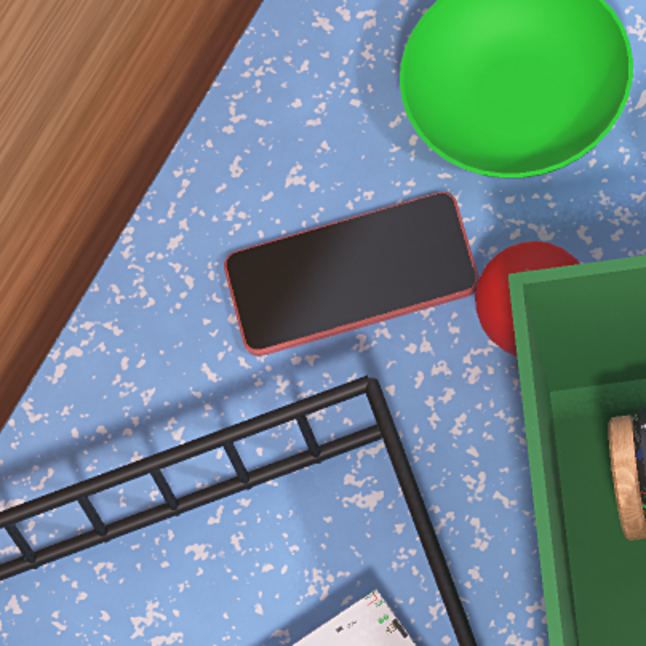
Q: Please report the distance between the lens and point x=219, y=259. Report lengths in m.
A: About 2.32 meters.
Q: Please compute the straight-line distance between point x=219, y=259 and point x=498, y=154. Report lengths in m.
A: About 0.2 meters.
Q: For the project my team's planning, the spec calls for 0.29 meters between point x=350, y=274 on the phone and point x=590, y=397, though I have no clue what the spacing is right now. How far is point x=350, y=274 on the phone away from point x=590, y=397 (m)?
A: About 0.18 meters.
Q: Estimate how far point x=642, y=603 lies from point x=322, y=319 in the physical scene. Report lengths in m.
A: About 0.29 meters.
